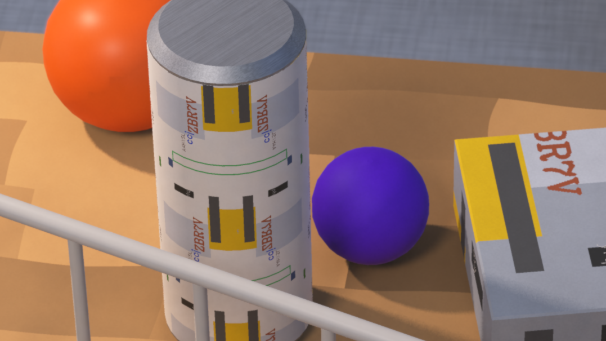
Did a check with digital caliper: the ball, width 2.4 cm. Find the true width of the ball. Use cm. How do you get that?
Actual size ≈ 2.4 cm, as given
So the width is 2.4 cm.
